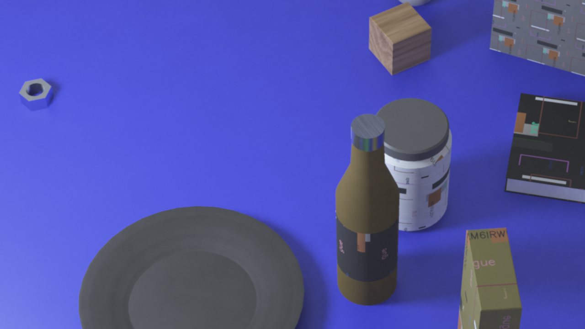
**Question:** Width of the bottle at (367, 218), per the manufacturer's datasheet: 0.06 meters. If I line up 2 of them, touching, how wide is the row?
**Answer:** 0.12 meters.

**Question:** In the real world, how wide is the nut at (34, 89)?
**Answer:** Around 0.04 meters.

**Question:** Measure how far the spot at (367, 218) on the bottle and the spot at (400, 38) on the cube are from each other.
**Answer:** Around 0.35 meters.

